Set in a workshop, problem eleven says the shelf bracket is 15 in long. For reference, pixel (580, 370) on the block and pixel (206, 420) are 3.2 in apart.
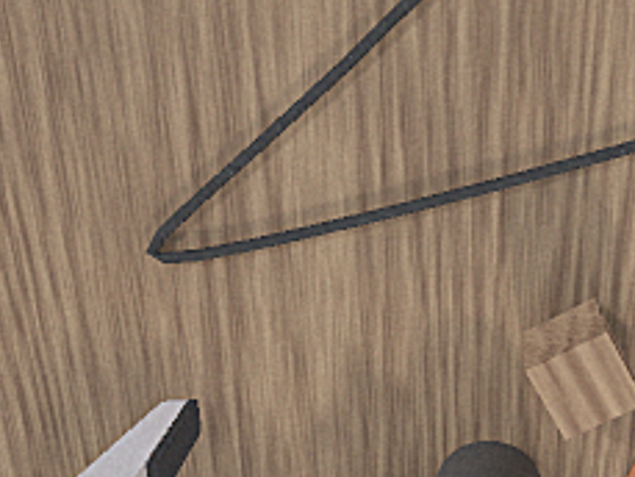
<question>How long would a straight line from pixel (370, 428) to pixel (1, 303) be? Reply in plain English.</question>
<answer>The straight-line distance between pixel (370, 428) and pixel (1, 303) is 3.1 in.</answer>
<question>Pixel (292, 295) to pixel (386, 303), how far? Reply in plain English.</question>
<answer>The direct distance between pixel (292, 295) and pixel (386, 303) works out to 0.7 in.</answer>
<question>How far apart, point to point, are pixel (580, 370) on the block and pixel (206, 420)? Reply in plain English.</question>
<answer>A straight line from pixel (580, 370) on the block to pixel (206, 420) would be 3.2 in long.</answer>
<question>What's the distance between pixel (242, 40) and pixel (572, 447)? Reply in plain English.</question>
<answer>The direct distance between pixel (242, 40) and pixel (572, 447) works out to 4.1 in.</answer>
